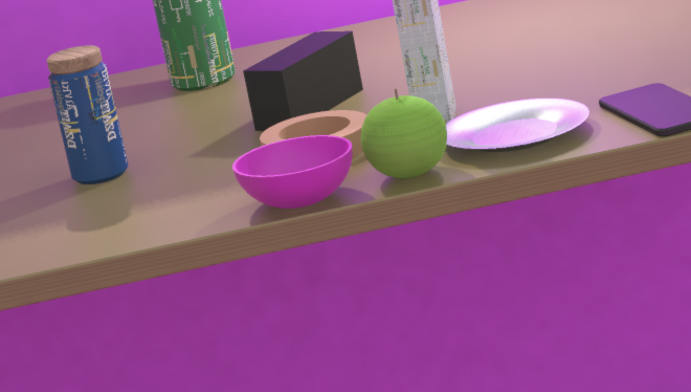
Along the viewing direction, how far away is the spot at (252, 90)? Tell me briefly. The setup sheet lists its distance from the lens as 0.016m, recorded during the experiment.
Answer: 0.016m can't be right. It looks like about 2.27m.
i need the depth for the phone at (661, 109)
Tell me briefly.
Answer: Estimated at 2.07m.
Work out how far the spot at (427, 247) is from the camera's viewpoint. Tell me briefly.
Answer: Maybe 2.81m.
